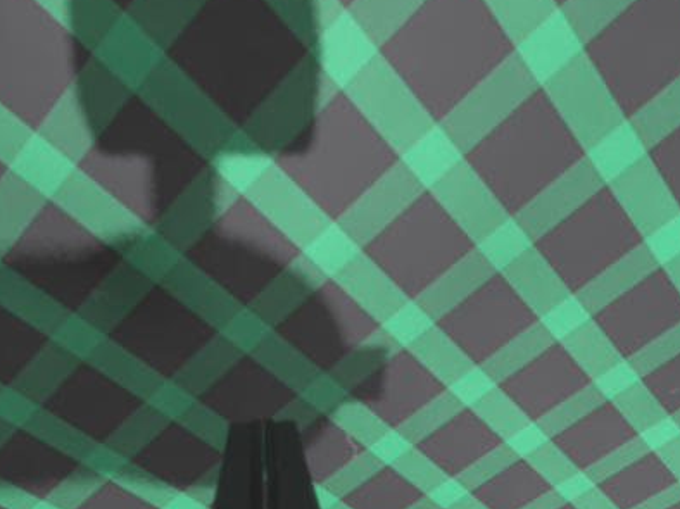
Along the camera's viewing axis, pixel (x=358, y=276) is 12 centimeters out.
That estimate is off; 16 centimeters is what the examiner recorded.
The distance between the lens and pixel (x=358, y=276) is 16 centimeters.
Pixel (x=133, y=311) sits 15 centimeters from the camera.
